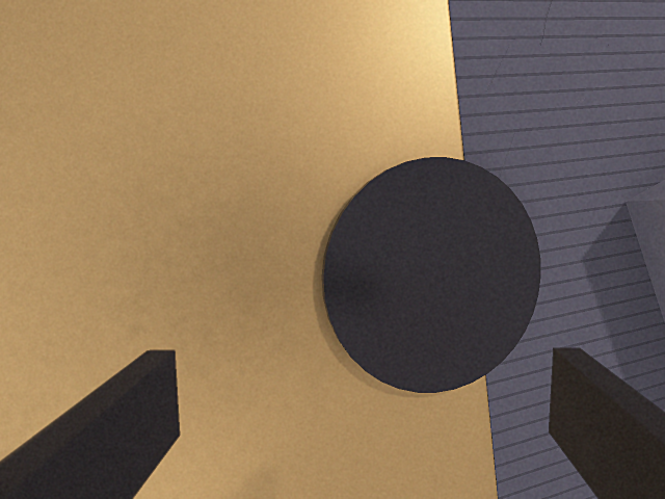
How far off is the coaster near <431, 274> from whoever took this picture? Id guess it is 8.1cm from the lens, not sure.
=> 19.4cm
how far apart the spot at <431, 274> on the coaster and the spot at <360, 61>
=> 9.2cm
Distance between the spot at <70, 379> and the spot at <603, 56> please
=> 26.2cm
